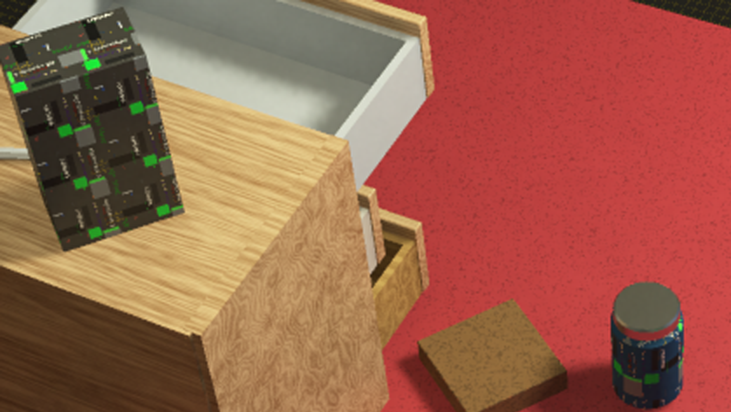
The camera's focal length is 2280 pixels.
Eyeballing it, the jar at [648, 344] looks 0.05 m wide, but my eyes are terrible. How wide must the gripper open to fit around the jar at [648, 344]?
Probably around 0.06 m.
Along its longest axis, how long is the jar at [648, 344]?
Roughly 0.12 m.
